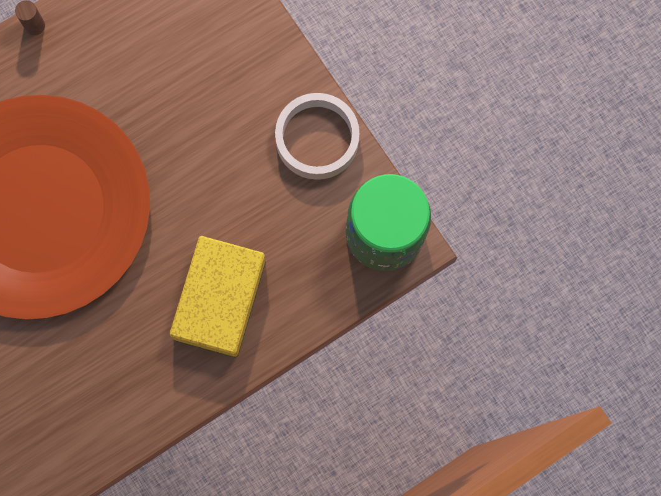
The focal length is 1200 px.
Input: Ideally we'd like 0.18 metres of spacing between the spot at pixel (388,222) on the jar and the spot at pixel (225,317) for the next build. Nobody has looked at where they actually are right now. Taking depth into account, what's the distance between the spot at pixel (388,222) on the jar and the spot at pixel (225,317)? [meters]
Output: 0.2
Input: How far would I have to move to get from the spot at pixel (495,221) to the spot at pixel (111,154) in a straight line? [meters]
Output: 1.02
